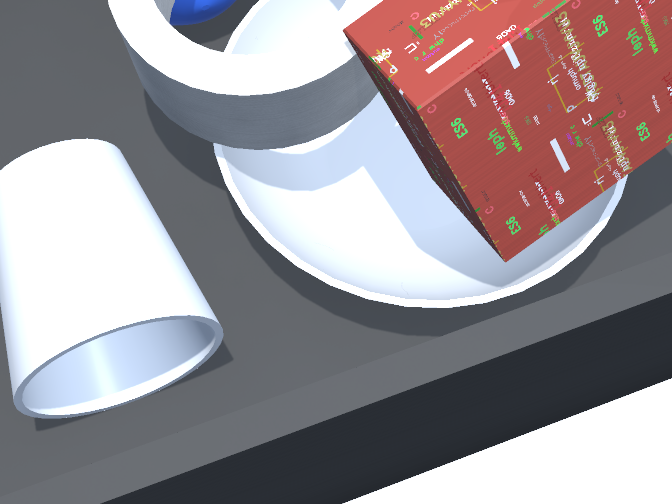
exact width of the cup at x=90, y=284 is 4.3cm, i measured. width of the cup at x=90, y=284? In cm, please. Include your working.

Real size = 4.3 cm (given)
There's nothing to calculate: the width is 4.3 cm.
